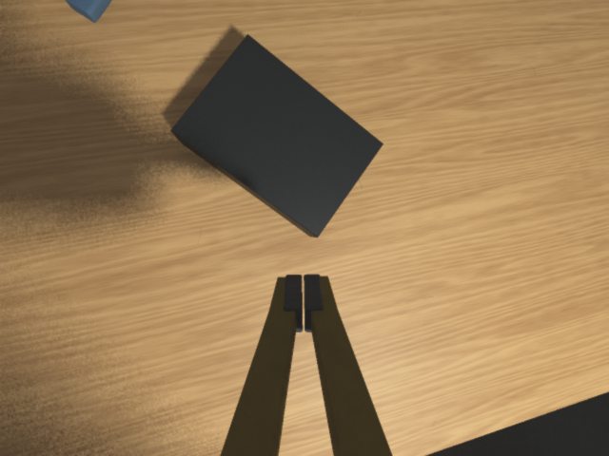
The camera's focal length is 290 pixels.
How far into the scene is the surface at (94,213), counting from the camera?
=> Roughly 20.1 centimetres
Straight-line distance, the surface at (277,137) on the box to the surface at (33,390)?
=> Roughly 23.8 centimetres
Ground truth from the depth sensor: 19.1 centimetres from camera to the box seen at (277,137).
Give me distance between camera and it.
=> 19.1 centimetres
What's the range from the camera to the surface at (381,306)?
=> Roughly 23.4 centimetres
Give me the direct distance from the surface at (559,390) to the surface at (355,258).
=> Roughly 22.9 centimetres
